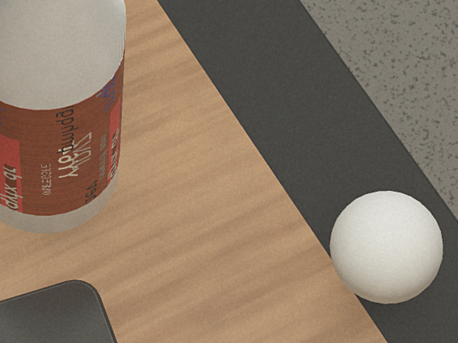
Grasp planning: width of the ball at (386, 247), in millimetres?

42

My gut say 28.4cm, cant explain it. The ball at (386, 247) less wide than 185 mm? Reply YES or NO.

YES

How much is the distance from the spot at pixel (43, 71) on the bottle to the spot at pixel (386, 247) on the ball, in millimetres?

149

